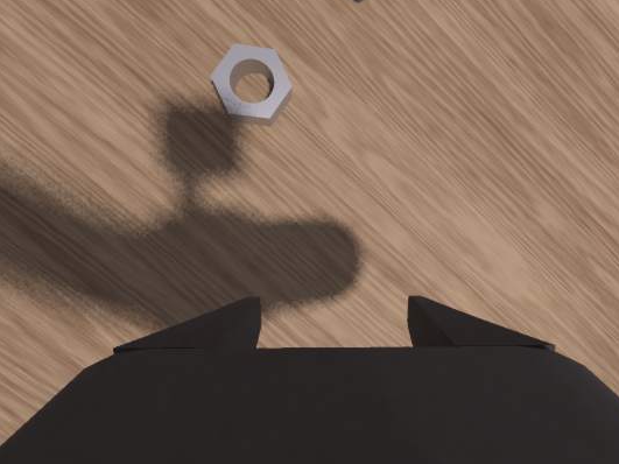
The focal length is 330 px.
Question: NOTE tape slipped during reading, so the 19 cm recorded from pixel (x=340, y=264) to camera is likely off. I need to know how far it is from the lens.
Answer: 21.5 cm.

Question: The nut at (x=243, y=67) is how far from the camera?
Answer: 18.9 cm.

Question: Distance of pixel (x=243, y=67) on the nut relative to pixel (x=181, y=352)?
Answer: 16.8 cm.

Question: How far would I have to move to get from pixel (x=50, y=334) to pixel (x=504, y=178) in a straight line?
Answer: 30 cm.

